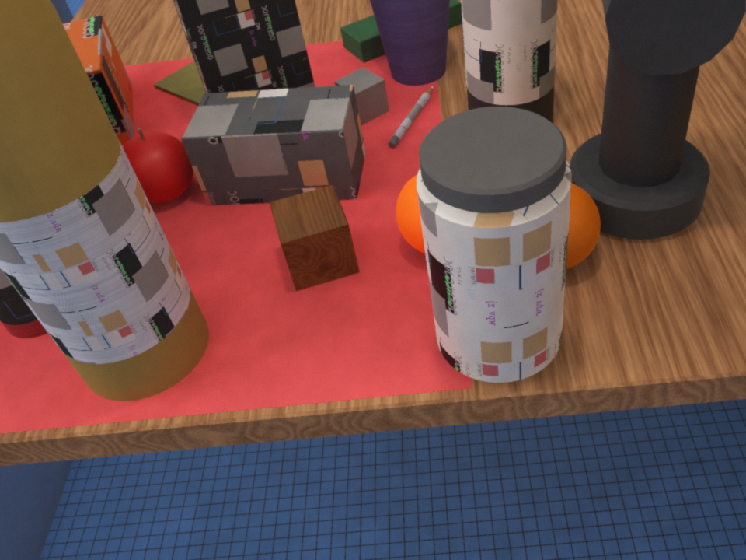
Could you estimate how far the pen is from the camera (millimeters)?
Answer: 651
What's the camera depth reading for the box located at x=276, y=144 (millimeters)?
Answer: 552
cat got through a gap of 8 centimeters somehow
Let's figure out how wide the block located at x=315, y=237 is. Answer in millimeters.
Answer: 48
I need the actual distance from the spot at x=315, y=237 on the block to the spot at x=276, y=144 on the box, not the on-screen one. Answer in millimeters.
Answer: 105
